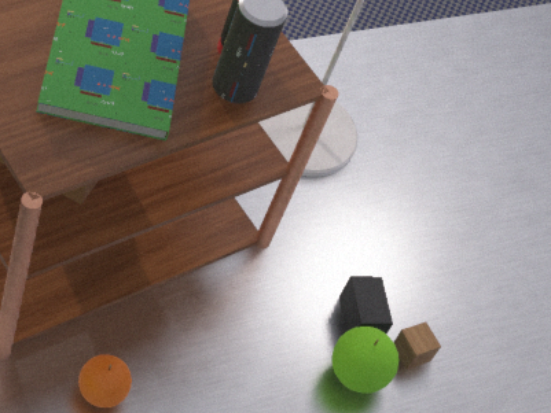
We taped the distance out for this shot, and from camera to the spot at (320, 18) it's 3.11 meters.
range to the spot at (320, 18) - 3.11 meters.
